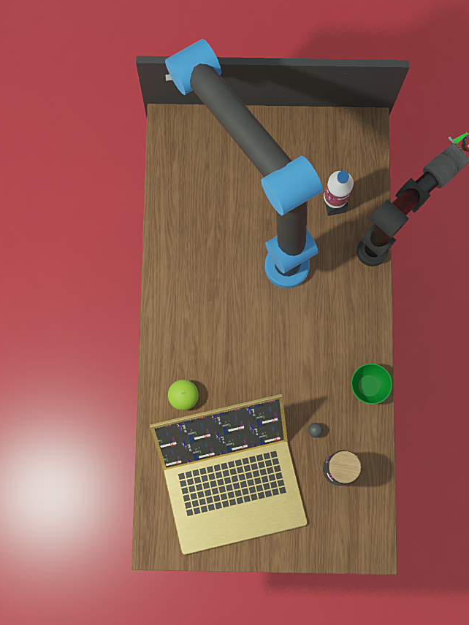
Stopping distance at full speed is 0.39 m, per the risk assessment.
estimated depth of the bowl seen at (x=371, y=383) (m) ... 2.59
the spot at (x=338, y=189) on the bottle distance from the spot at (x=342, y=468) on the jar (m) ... 0.71
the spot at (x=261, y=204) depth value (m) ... 2.69
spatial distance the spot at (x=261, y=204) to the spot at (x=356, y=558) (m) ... 0.98
